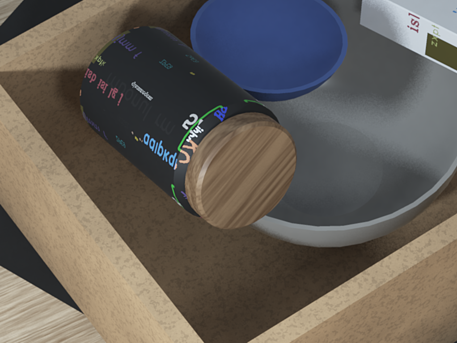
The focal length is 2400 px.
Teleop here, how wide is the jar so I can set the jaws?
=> 0.07 meters
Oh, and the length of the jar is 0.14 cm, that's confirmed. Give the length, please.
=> I think there's been a mix-up: it looks like 0.14 meters, not 0.14 cm.
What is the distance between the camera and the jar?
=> 1.31 meters
